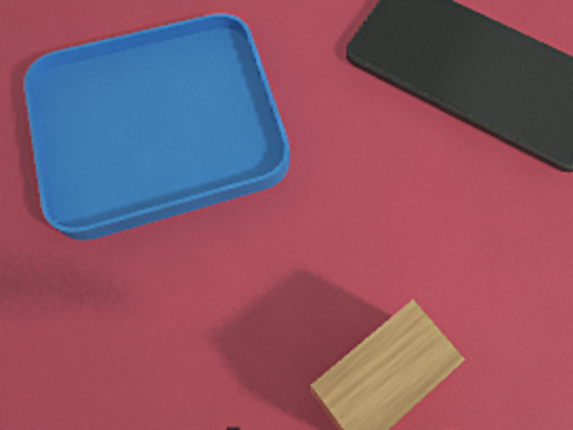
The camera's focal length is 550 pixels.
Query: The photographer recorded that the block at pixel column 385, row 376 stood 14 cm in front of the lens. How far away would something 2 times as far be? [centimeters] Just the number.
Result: 28
